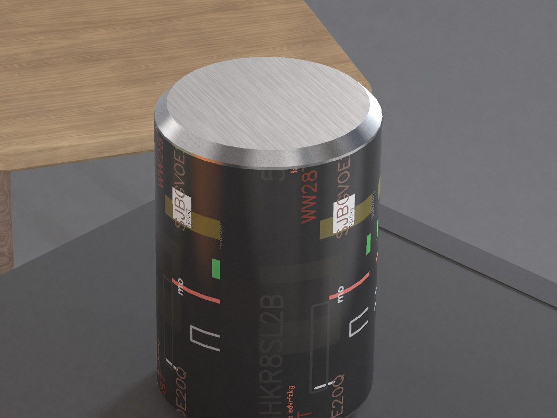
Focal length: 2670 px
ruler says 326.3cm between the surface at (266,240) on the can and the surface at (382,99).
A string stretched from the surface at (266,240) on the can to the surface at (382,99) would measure 326.3cm.
